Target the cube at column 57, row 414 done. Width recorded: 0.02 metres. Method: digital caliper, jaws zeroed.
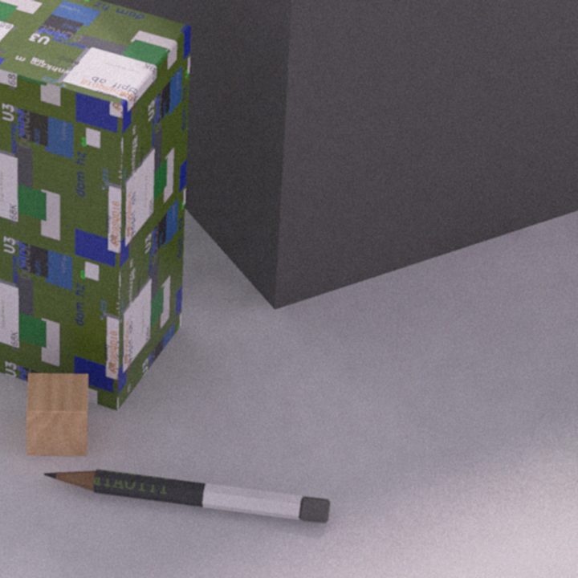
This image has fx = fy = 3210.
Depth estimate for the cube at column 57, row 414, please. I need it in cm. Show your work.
True size = 2.0 cm (from the question)
Opposite edges: (26, 414), (86, 415)
Size in the image = √((86 - 26)² + (415 - 414)²) = 60 px
Distance = focal length · true size / size in the image = 3210 · 2.0 / 60 = 107.0 cm
